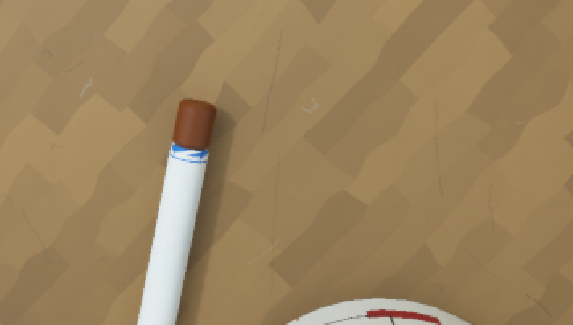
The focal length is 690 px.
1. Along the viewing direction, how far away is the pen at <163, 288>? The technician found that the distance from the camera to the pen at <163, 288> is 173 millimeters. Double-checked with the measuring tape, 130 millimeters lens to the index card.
173 millimeters
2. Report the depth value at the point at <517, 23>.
About 172 millimeters
